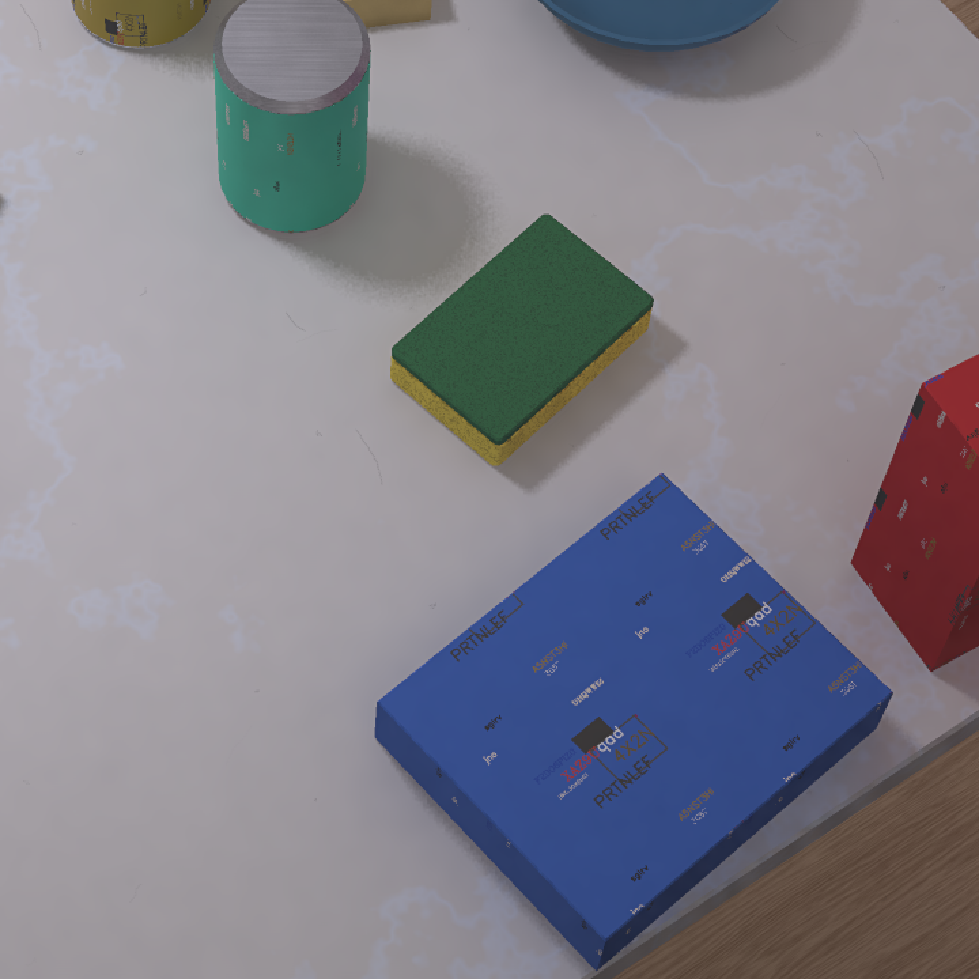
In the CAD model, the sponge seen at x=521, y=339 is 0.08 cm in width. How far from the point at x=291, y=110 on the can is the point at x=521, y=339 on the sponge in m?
~0.16 m
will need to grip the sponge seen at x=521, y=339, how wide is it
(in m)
I think there's been a mix-up: it looks like 0.08 m, not 0.08 cm.
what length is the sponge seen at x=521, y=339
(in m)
~0.11 m
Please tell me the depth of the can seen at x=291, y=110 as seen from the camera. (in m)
~1.31 m
